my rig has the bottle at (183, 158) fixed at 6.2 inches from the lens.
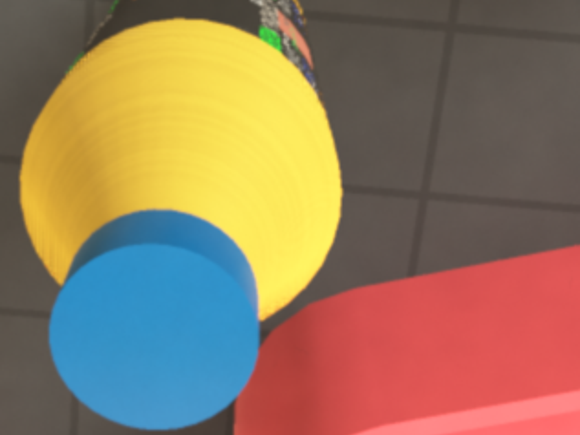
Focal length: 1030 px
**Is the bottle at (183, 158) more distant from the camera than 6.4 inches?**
no

